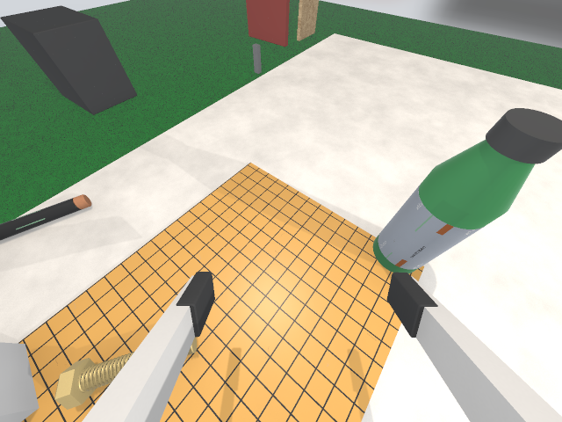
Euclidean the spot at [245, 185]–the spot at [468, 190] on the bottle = 22.8 cm
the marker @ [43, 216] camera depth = 24.2 cm
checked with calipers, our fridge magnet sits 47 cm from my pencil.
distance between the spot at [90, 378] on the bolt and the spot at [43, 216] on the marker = 19.5 cm
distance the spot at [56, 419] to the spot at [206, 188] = 23.4 cm
